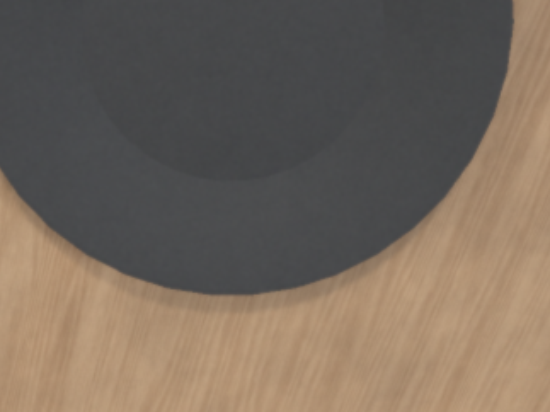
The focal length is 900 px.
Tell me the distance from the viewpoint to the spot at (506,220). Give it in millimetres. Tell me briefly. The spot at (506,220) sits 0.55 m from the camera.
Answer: From what you told me, 550 mm.
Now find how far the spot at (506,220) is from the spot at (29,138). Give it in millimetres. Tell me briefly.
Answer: It comes to 284 mm.
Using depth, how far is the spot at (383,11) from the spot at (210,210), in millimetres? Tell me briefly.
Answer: 147 mm
